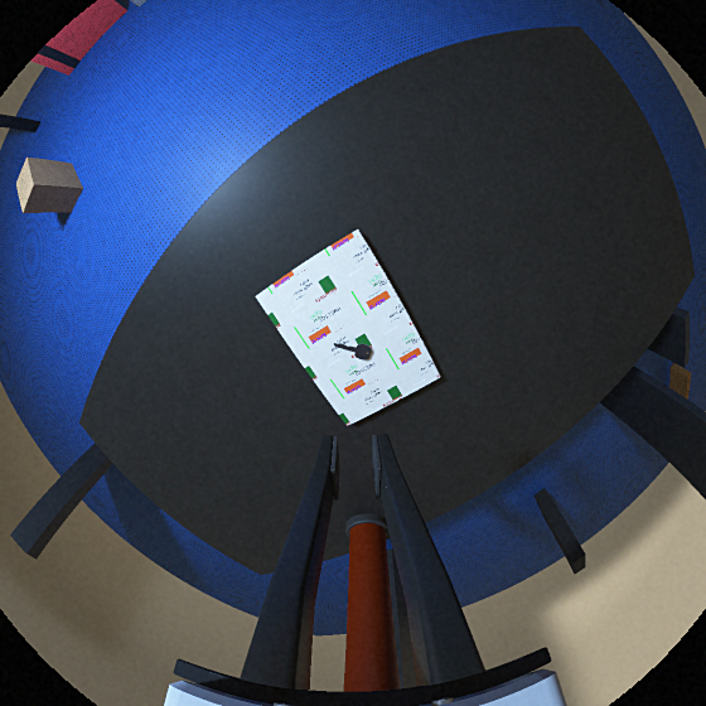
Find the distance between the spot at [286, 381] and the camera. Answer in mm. 381
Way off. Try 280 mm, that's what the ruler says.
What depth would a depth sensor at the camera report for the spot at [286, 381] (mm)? 280
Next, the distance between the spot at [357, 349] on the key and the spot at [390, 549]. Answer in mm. 1570
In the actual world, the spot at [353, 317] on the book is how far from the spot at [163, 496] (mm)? 480
